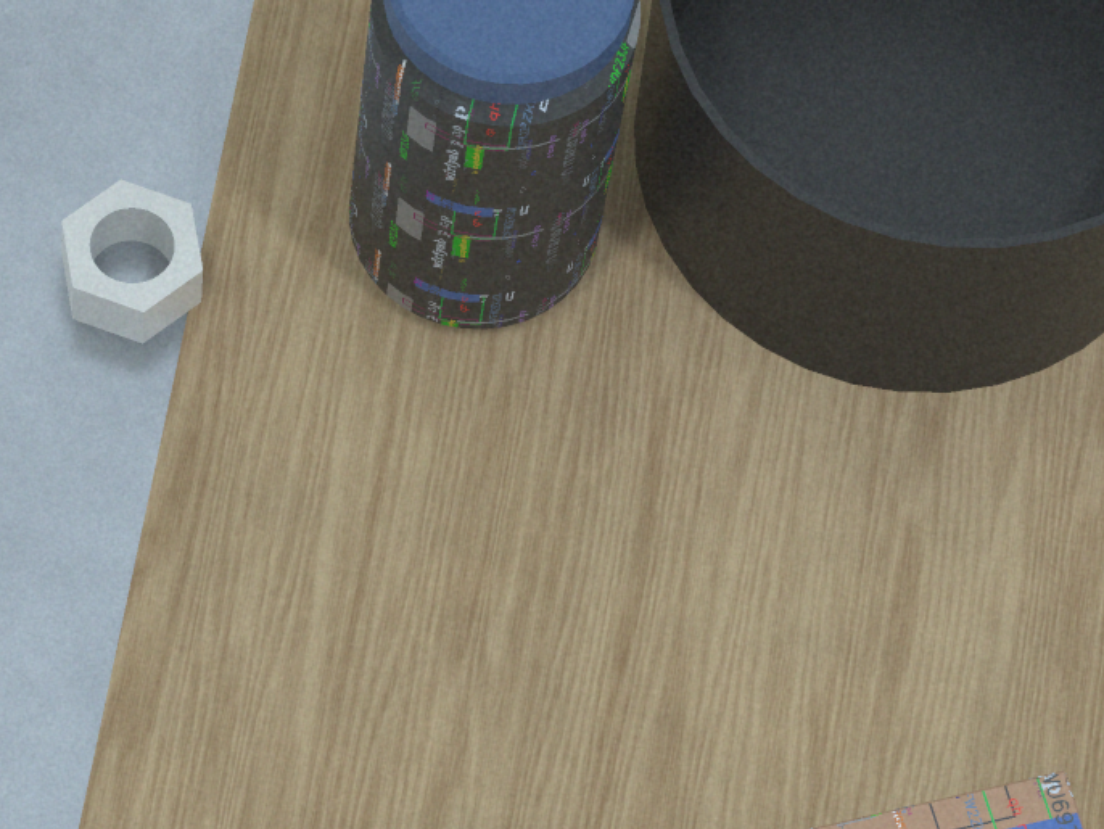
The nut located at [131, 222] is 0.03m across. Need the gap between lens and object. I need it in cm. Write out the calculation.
Real size = 3.0 cm (as stated)
Edges: (64, 272), (198, 250)
Size in pixels = sqrt((198 - 64)^2 + (272 - 250)^2) = 136 px
Focal length ≈ 5430 px
Depth = focal length * real size / size in pixels = 5430 * 3.0 / 136 = 119.8 cm
